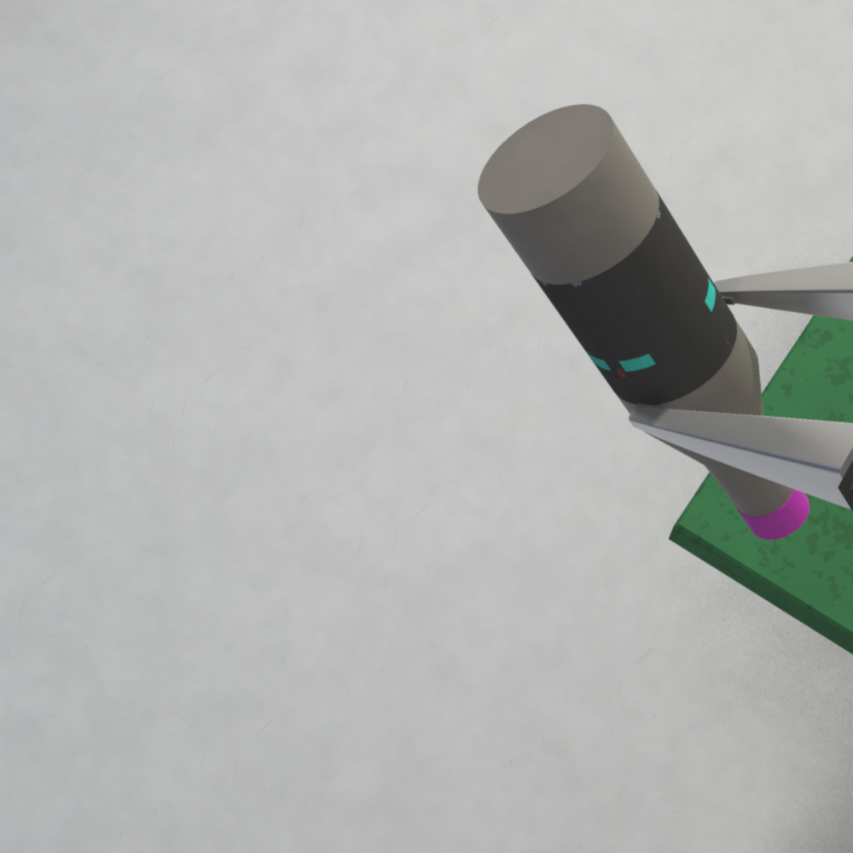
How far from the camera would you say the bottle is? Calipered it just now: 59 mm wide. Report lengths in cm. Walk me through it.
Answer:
Actual size ≈ 5.9 cm (your figure)
Opposite edges: (564, 319), (688, 242)
Apparent size = √((688 − 564)² + (319 − 242)²) = 146 px
Focal length ≈ 1750 px
Distance = focal length × actual size / apparent size = 1750 × 5.9 / 146 = 70.7 cm
